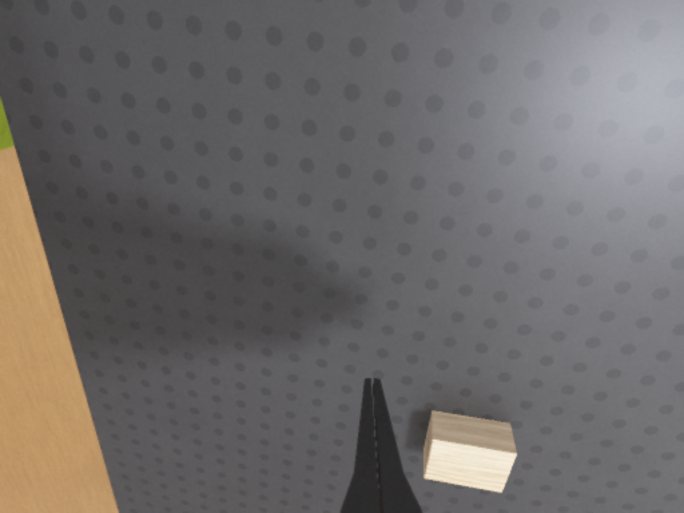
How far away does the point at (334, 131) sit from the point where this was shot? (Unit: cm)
The depth is 16.5 cm.
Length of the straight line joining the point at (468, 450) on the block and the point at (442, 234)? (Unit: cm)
Estimated: 11.3 cm.
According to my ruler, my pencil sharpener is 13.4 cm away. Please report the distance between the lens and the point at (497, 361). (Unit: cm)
20.5 cm or so.
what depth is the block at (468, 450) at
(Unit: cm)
About 21.1 cm from the camera.
